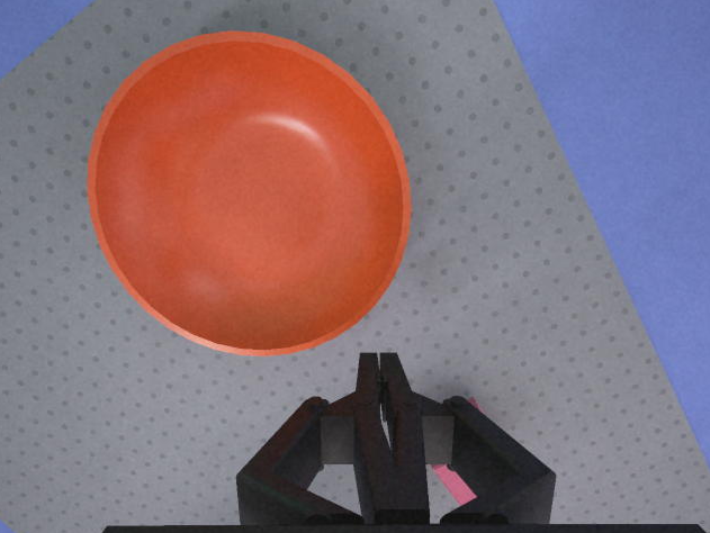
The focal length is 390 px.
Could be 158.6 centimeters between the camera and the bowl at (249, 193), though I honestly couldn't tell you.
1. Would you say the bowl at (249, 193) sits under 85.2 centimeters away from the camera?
Yes
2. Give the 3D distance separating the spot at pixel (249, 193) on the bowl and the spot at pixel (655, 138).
Roughly 17.7 centimeters
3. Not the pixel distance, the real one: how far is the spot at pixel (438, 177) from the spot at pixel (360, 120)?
Roughly 4.6 centimeters
